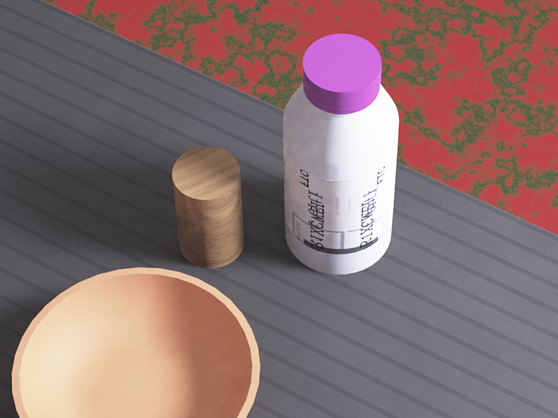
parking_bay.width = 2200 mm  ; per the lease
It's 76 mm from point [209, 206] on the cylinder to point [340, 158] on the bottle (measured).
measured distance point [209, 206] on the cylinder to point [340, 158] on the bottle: 76 mm
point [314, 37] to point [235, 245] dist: 1509 mm
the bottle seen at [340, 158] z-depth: 770 mm
